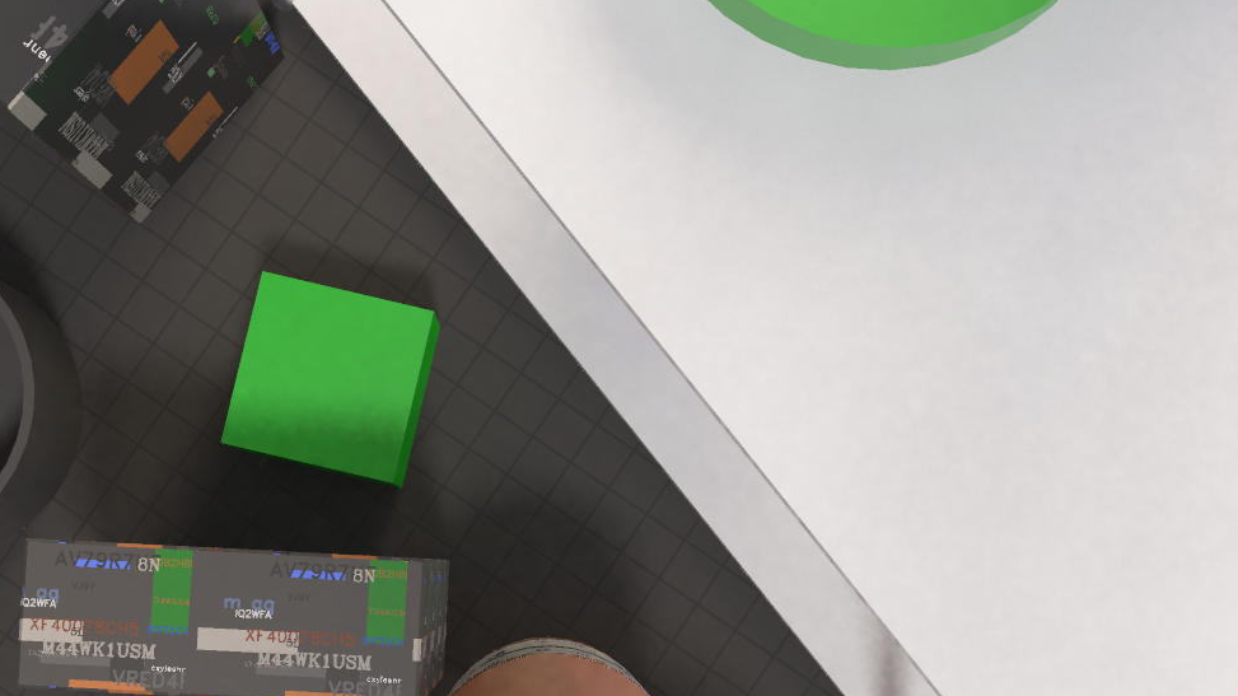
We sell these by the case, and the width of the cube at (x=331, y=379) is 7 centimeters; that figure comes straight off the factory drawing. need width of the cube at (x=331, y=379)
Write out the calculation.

Real span = 7.0 cm (as stated)
No estimate is needed, so the answer is 7.0 cm.
